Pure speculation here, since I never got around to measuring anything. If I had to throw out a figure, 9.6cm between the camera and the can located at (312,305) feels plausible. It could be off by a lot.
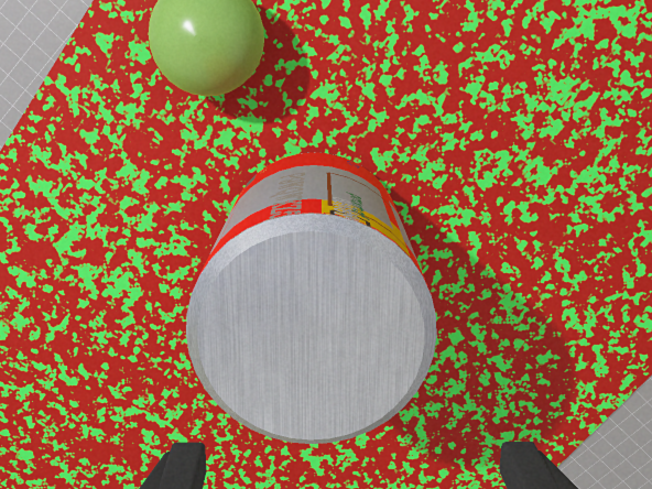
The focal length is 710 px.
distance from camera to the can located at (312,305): 20.2cm
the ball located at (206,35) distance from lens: 24.6cm
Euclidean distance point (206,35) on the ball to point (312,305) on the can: 10.6cm
